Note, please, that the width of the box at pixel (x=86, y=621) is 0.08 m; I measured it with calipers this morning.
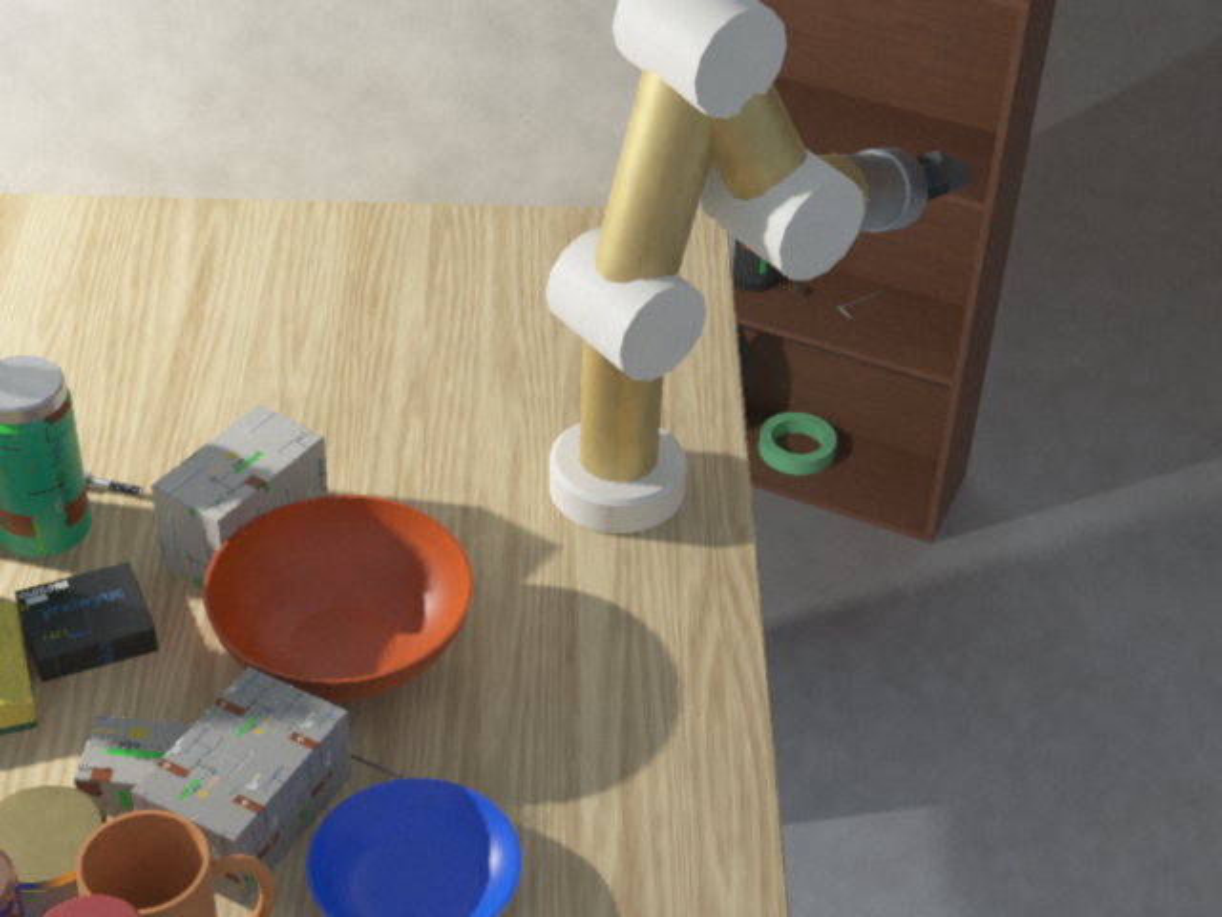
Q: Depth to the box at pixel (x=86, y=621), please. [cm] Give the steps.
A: Real size ≈ 8.0 cm (as stated)
Edges: (27, 637), (147, 604)
Size in pixels = √((147 - 27)² + (637 - 604)²) = 124 px
Focal length ≈ 2170 px
Distance = focal length · real size / size in pixels = 2170 · 8.0 / 124 = 140.0 cm
